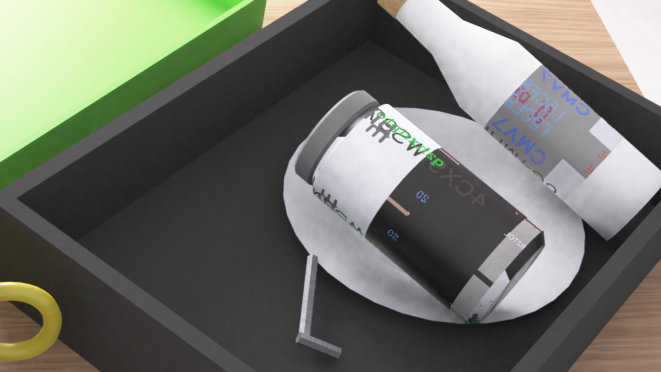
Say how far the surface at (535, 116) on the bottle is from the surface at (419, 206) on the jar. About 14.4 centimeters.
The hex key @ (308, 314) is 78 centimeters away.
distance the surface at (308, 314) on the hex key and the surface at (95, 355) About 13 centimeters.
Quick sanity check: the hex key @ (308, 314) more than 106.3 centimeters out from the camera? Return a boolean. False
